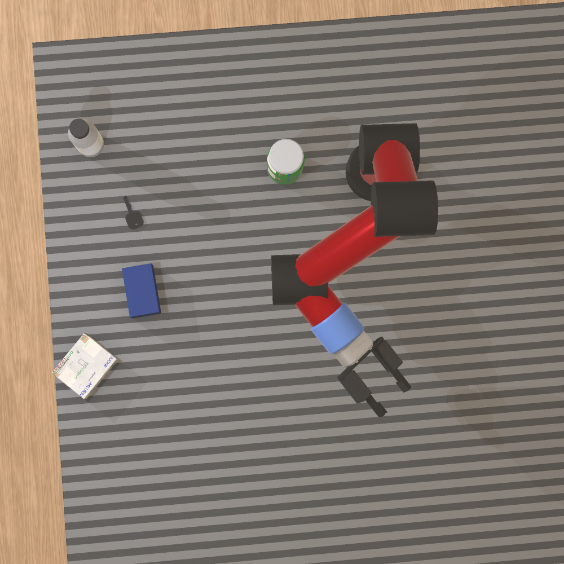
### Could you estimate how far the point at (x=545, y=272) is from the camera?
around 5.8 feet

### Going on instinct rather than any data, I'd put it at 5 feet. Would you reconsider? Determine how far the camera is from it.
around 5.8 feet

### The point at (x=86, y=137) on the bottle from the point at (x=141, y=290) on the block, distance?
around 0.9 feet

